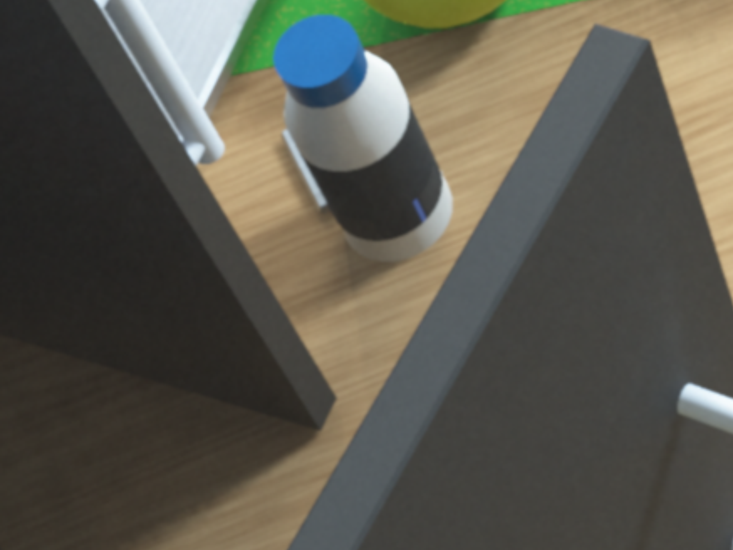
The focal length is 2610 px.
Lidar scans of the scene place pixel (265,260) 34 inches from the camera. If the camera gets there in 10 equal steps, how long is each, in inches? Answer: 3.4 inches.
